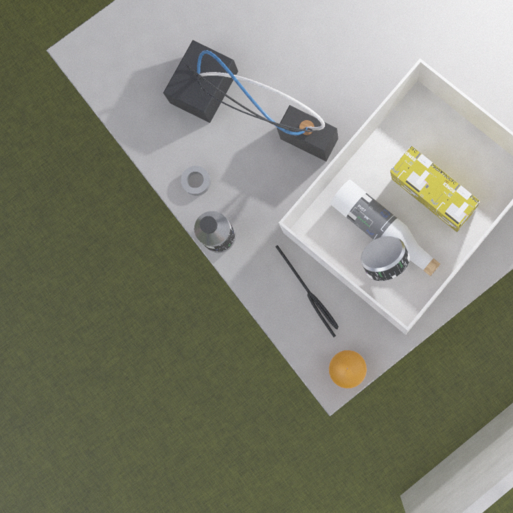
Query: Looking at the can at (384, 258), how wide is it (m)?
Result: ~0.08 metres
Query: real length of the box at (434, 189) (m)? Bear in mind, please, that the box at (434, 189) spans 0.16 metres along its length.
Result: 0.16 metres
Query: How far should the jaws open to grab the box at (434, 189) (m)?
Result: ~0.07 metres
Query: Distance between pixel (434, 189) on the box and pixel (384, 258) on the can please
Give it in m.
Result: ~0.15 metres
